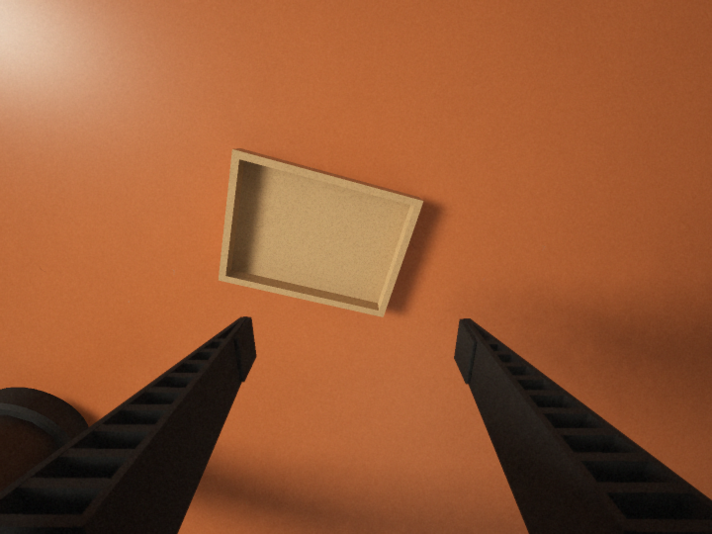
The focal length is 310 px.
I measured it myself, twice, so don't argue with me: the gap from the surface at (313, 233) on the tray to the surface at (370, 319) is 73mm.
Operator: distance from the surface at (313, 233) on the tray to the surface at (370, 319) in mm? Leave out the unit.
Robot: 73
